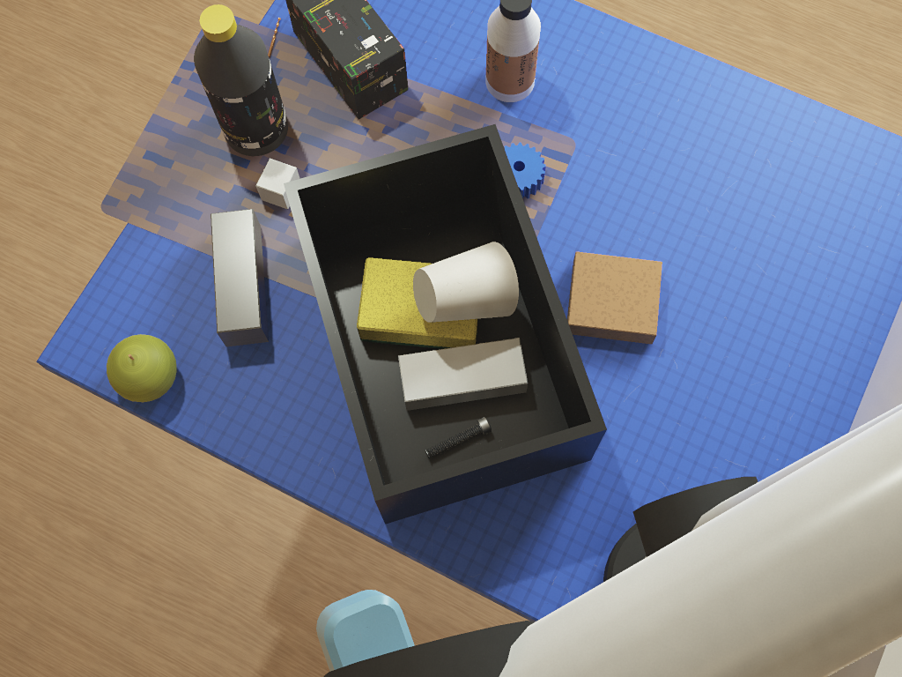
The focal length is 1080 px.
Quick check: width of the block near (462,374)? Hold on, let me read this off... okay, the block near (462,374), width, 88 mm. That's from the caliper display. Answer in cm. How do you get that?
Physical span = 8.8 cm, as given
There's nothing to calculate: the width is 8.8 cm.
